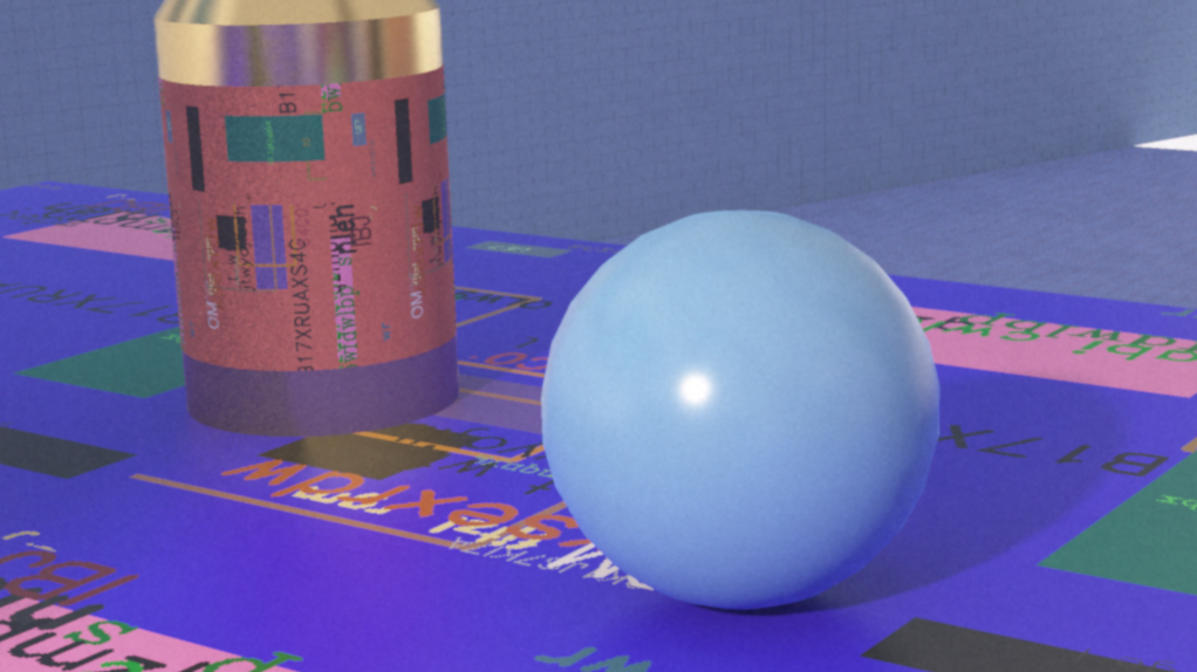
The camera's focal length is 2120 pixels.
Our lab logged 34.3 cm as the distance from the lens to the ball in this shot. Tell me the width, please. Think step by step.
Depth ~ 34.3 cm (your figure)
Endpoints: (541, 409), (938, 409)
Size in the image = 938 - 541 = 397 px
Physical size = depth * size in the image / focal length = 34.3 * 397 / 2120 = 6.4 cm
